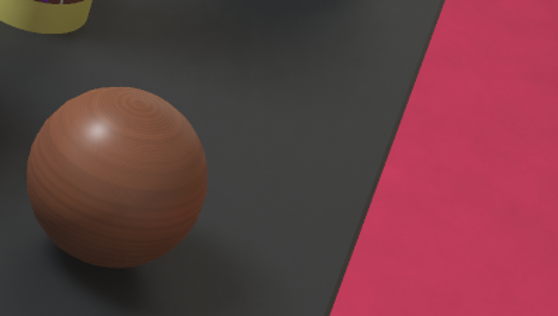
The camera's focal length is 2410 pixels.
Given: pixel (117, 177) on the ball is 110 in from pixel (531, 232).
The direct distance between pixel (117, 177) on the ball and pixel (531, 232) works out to 110 in.
